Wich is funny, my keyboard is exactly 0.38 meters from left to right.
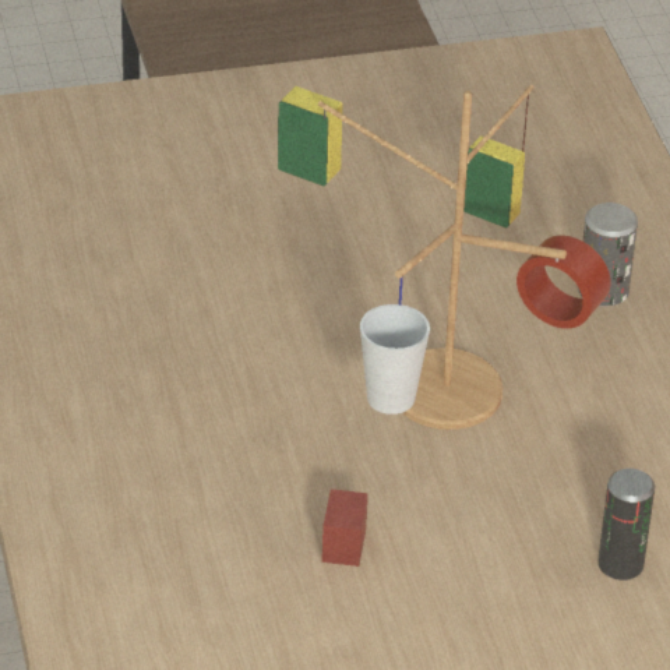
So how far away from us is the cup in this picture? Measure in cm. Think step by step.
Actual span ≈ 6.6 cm
Opposite edges: (363, 359), (422, 359)
Apparent span = 422 − 363 = 59 px
Focal length ≈ 2880 px
Depth = focal length × actual span ÷ apparent span = 2880 × 6.6 ÷ 59 = 322.2 cm
